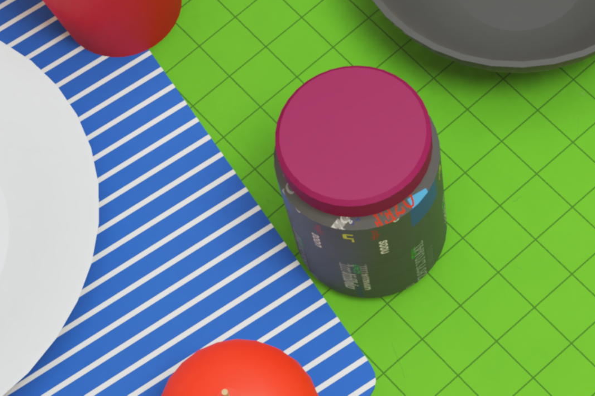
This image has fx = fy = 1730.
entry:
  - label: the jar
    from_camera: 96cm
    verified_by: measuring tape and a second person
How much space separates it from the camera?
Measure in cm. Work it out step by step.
Distance from the camera ≈ 96.0 cm (from the question)
There's nothing to calculate: the depth is 96.0 cm.
